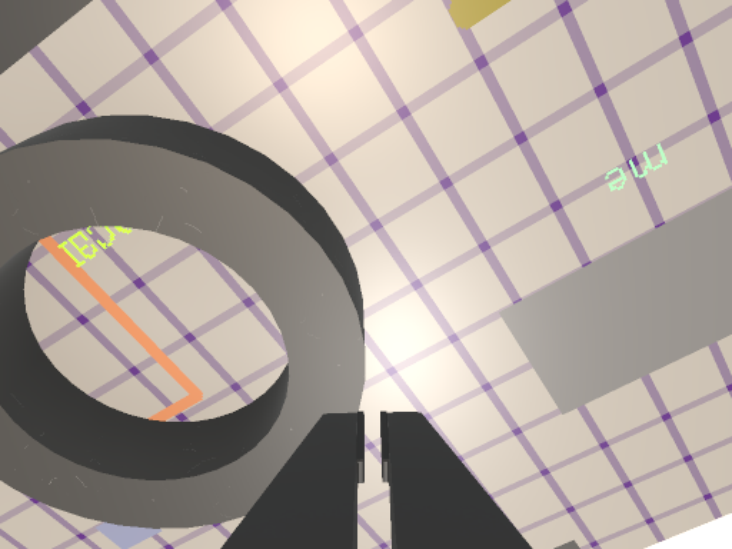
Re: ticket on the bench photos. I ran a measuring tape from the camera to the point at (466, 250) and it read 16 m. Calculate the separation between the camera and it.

Roughly 16 centimetres. The 16 m figure must have the wrong number or unit.

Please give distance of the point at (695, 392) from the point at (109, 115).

18.6 centimetres.

